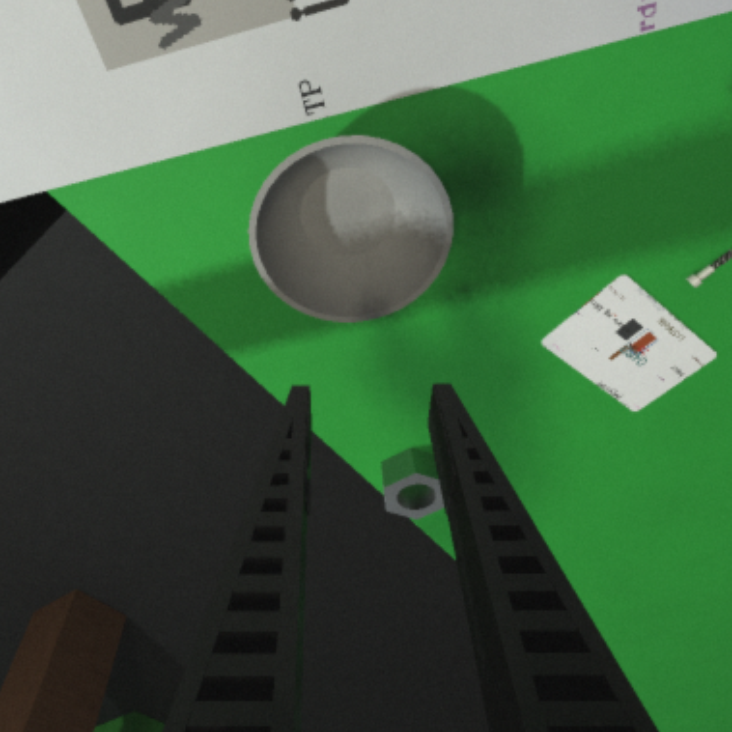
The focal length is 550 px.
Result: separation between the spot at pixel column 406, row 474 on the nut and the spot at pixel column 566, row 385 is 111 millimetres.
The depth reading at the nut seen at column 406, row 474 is 356 millimetres.
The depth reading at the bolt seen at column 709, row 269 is 293 millimetres.
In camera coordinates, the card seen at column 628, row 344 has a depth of 326 millimetres.
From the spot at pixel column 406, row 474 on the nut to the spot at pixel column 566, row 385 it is 111 millimetres.
